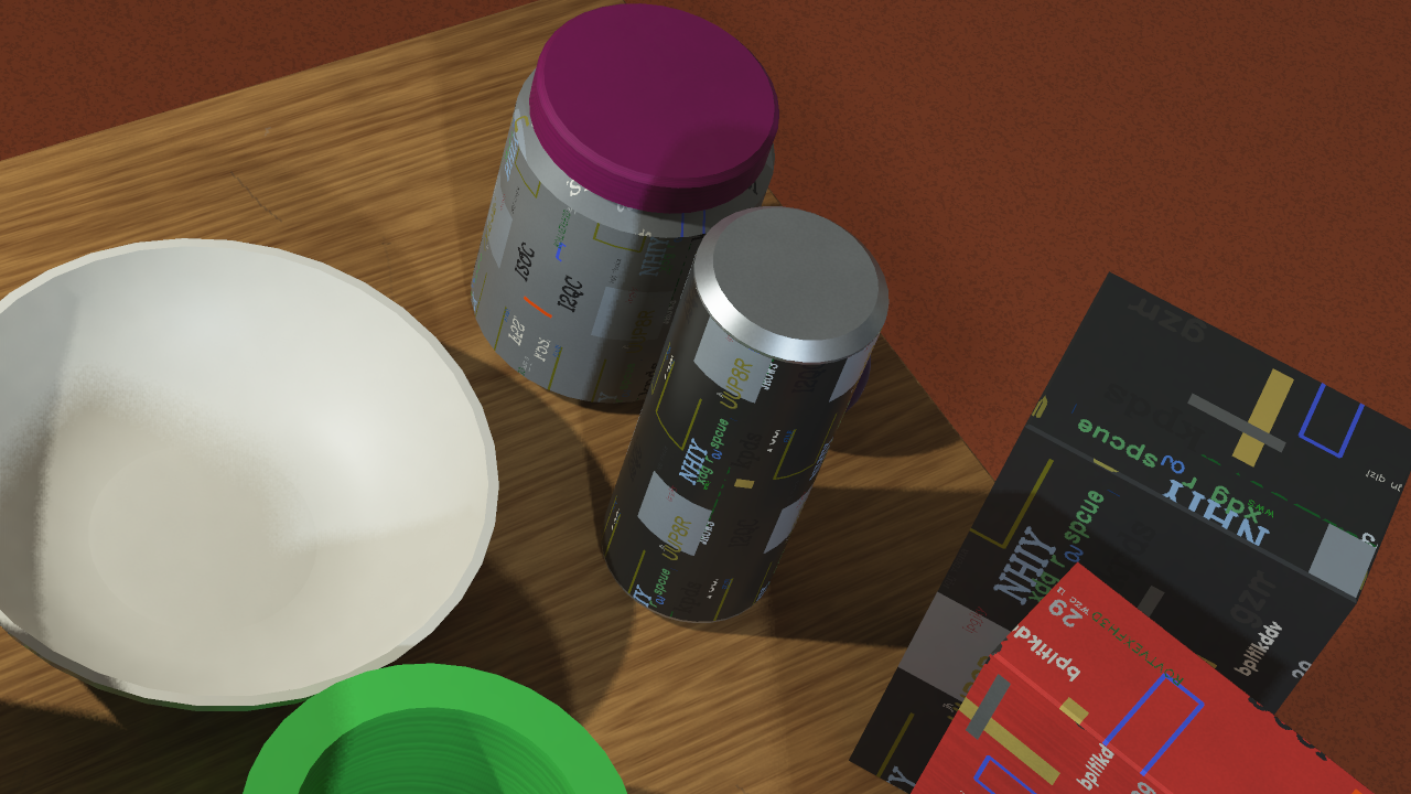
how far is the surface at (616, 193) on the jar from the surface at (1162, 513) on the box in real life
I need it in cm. 19.5 cm
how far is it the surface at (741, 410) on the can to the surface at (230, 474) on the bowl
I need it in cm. 16.6 cm
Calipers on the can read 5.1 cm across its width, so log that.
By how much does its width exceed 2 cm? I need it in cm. 3.1 cm
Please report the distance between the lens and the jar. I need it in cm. 78.9 cm
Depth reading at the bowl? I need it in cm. 81.3 cm
